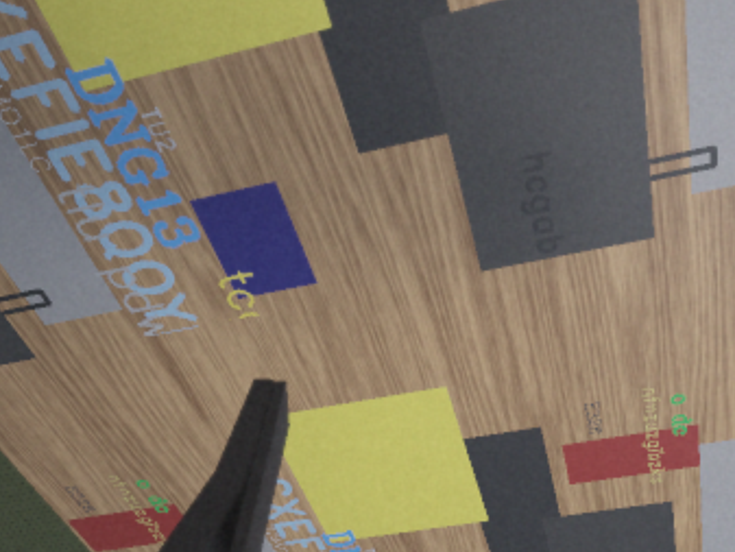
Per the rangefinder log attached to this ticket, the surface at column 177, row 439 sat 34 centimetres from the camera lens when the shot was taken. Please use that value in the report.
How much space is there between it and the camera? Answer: 34 centimetres
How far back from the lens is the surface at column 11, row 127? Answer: 24.1 centimetres
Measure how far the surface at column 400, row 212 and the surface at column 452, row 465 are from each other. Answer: 15.5 centimetres
